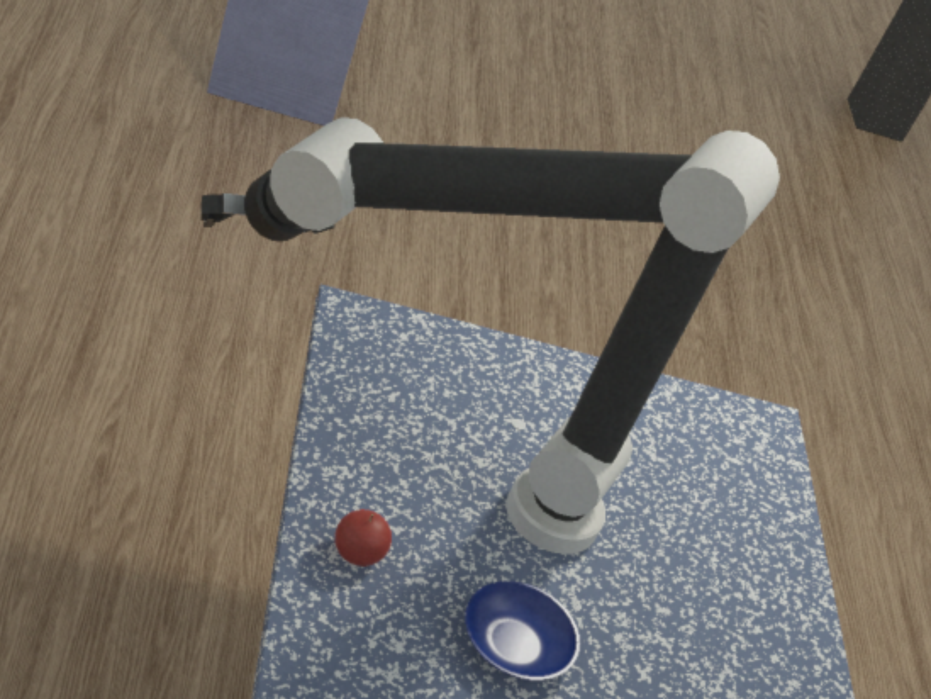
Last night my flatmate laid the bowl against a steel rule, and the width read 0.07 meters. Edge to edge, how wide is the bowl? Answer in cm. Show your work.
Real span = 7.0 cm (given)
There's nothing to calculate: the width is 7.0 cm.
